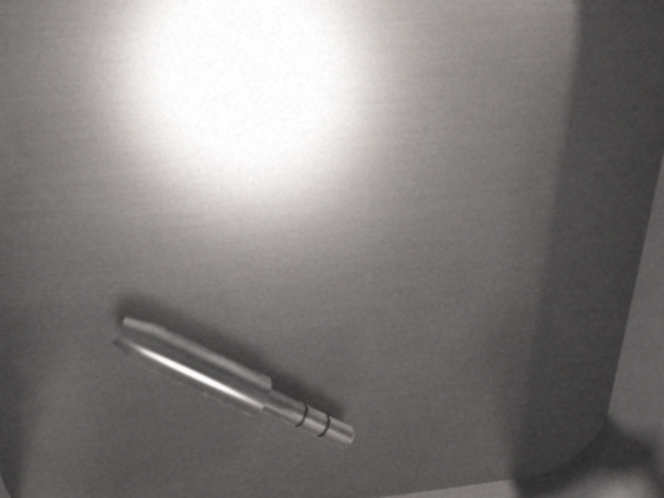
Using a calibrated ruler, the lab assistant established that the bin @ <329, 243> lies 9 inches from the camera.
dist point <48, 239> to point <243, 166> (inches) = 2
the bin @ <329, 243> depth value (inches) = 9
